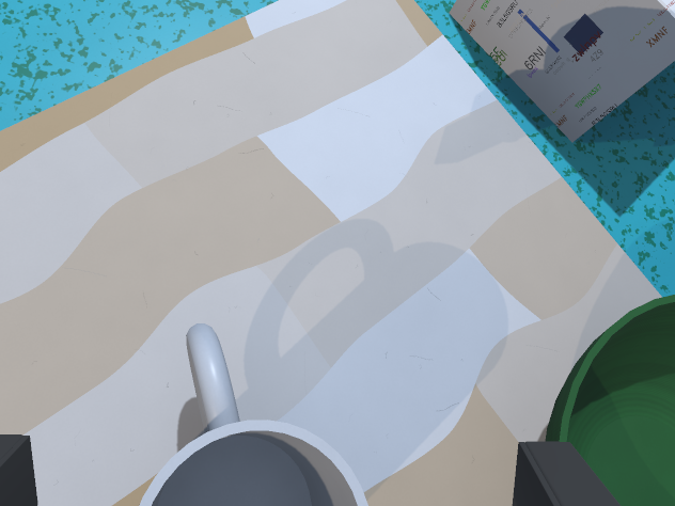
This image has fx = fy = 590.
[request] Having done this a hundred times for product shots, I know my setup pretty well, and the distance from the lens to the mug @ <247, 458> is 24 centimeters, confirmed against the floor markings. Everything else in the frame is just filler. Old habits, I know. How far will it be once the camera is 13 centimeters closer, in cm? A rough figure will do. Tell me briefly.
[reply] That comes to 11 centimeters.
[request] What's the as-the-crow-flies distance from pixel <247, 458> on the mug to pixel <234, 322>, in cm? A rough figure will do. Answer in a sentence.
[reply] The Euclidean distance from pixel <247, 458> on the mug to pixel <234, 322> measures 6 centimeters.
